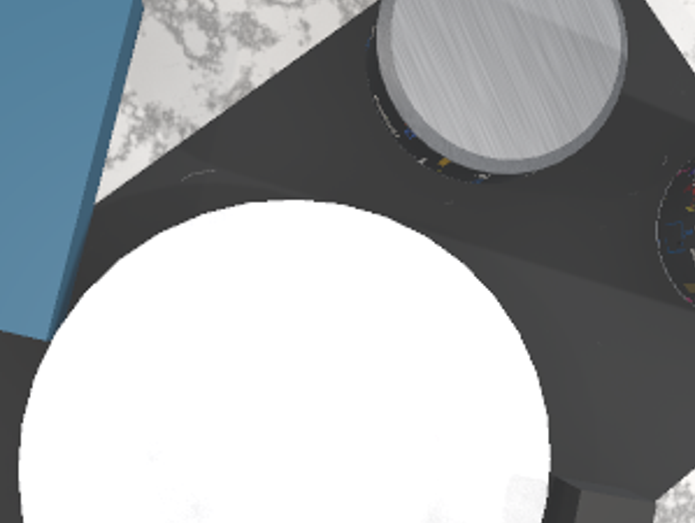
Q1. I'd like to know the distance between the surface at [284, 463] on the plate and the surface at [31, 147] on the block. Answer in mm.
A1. 131 mm.

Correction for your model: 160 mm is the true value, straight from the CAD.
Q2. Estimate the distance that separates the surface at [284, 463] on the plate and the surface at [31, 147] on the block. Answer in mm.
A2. 160 mm.

